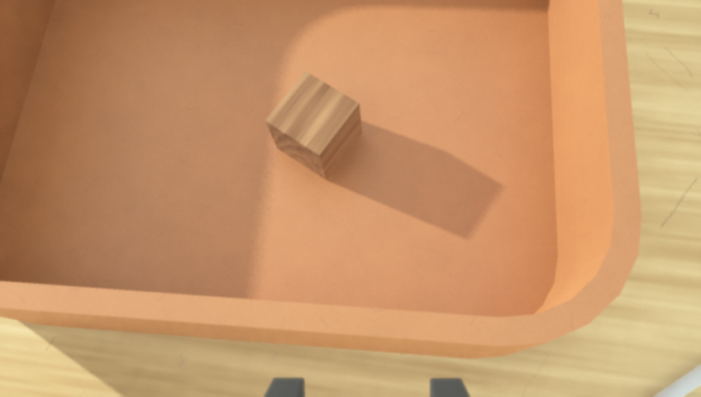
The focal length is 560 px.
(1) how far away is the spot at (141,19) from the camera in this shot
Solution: 10.1 inches
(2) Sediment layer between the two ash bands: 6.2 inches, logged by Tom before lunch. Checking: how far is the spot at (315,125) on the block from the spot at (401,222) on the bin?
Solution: 2 inches
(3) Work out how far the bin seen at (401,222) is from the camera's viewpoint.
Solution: 8.5 inches
